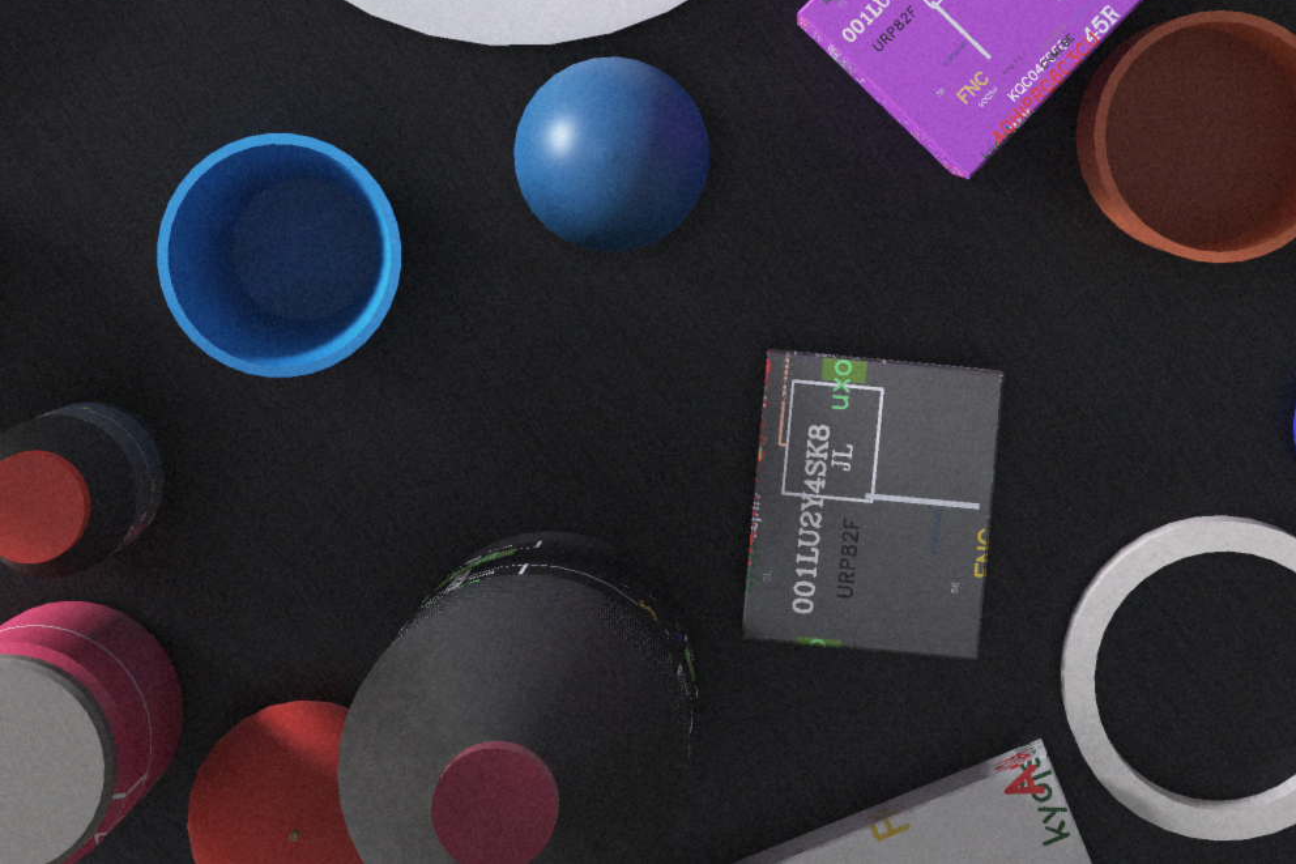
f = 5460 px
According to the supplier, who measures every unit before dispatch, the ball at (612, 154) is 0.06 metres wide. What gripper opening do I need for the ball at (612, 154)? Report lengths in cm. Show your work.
Physical span = 6.0 cm (your figure)
So the width is 6.0 cm.
